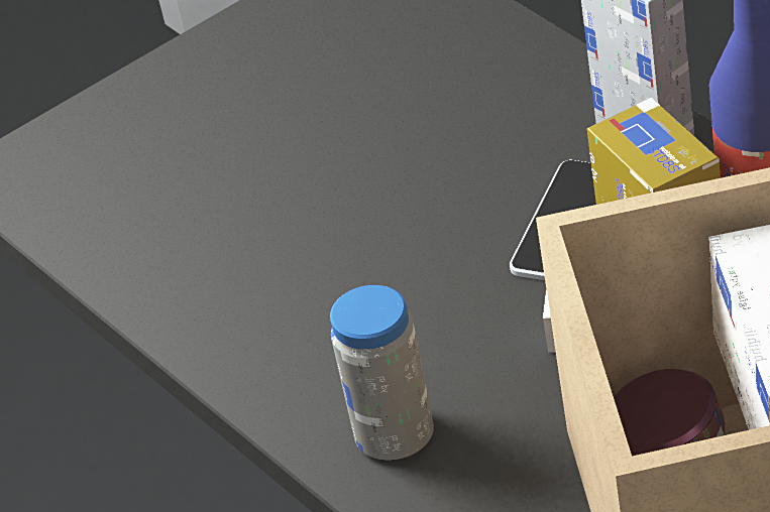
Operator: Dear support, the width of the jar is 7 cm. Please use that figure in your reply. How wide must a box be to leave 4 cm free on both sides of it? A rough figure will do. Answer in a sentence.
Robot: Going by the figure you gave, it's 15 cm.
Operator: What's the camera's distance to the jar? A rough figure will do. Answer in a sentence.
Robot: That's 227 cm.
